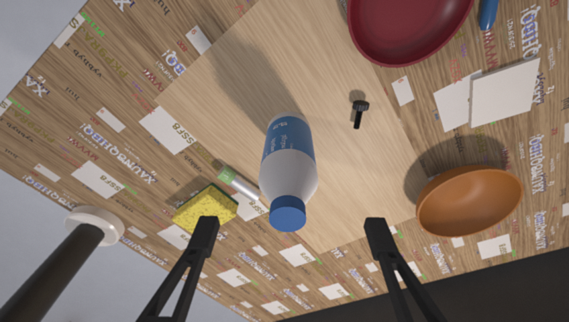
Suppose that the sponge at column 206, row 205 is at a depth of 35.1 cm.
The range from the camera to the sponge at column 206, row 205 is 35.1 cm.
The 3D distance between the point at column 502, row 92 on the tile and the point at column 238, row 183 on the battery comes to 34.7 cm.
